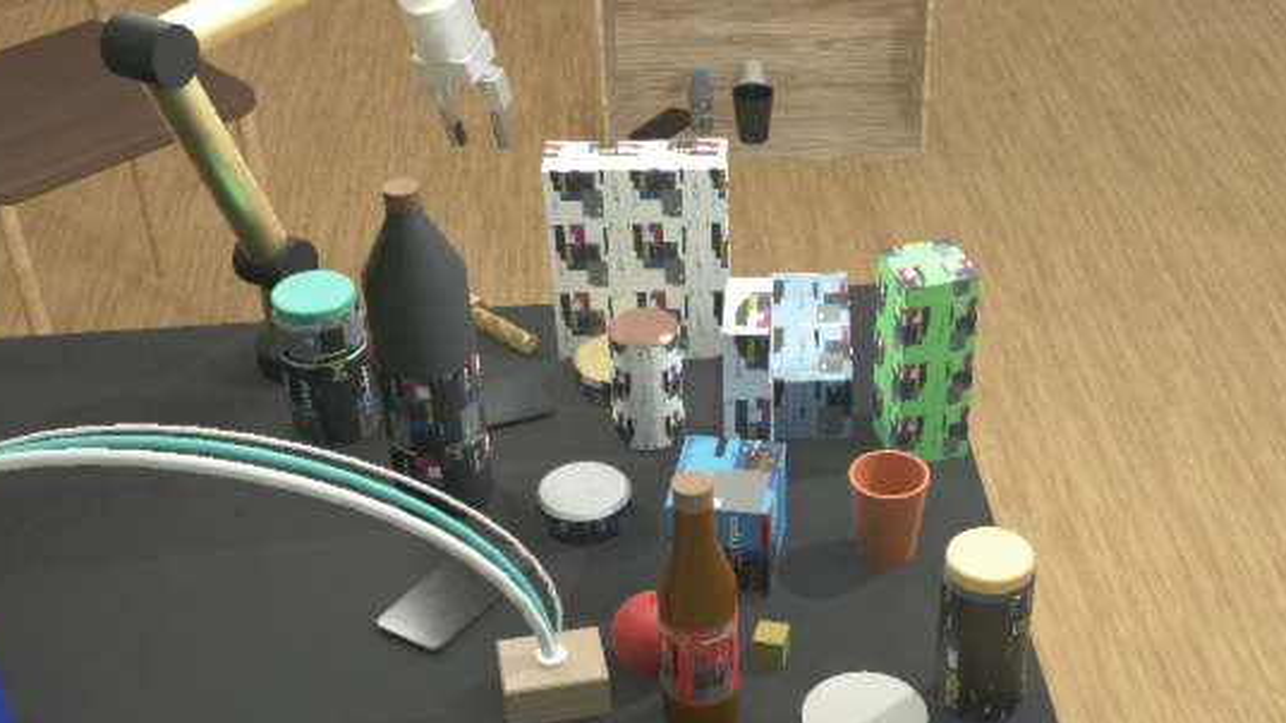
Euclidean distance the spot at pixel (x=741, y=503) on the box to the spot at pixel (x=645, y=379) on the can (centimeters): 21
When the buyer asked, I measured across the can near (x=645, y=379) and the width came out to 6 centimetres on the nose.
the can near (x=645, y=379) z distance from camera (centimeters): 160
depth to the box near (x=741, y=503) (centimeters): 145
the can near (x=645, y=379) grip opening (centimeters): 6
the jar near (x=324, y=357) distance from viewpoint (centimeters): 160
